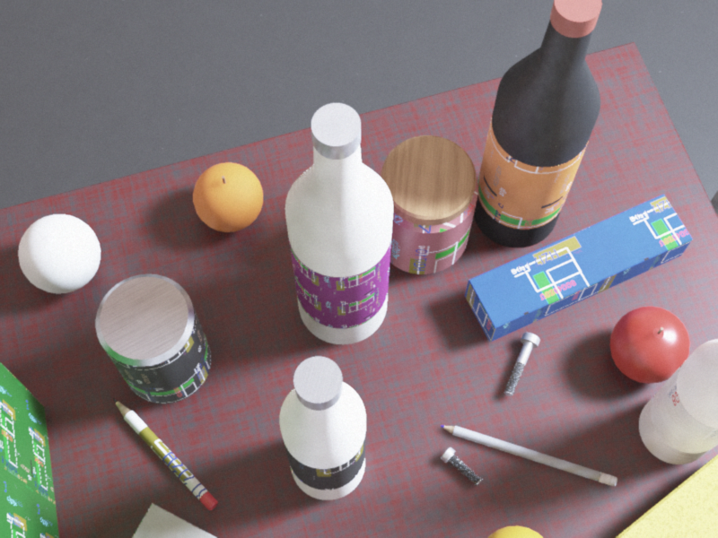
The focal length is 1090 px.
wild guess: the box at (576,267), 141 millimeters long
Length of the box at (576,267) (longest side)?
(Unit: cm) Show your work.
Distance ~ 91.9 cm
Edges: (474, 313), (680, 220)
Span in the image = sqrt((680 - 474)**2 + (313 - 220)**2) = 226 px
Physical span = distance * span in the image / focal length = 91.9 * 226 / 1090 = 19.1 cm
